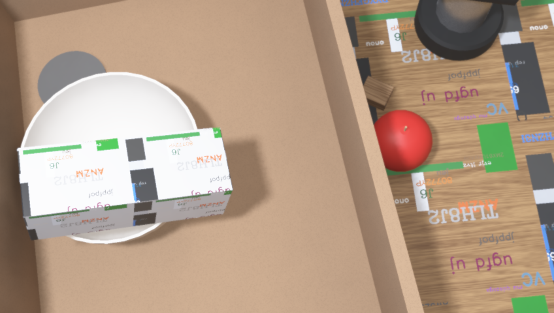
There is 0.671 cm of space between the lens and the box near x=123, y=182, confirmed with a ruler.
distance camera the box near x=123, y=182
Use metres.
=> It looks closer to 0.671 m, so I'd double-check that 0.671 cm.
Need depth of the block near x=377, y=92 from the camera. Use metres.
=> The block near x=377, y=92 sits about 0.86 m away.
